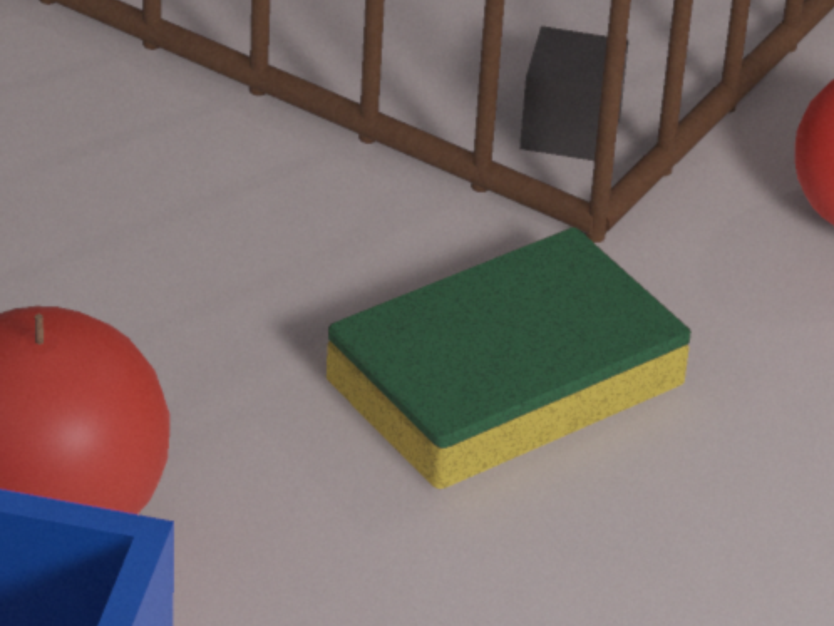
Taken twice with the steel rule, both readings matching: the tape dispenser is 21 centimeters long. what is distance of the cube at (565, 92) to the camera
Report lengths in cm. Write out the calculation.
Physical span ~ 4.7 cm
Opposite edges: (556, 155), (569, 30)
Span in pixels = sqrt((569 - 556)**2 + (155 - 30)**2) = 126 px
Focal length ~ 3520 px
Distance from the camera = focal length * physical span / span in pixels = 3520 * 4.7 / 126 = 131.3 cm
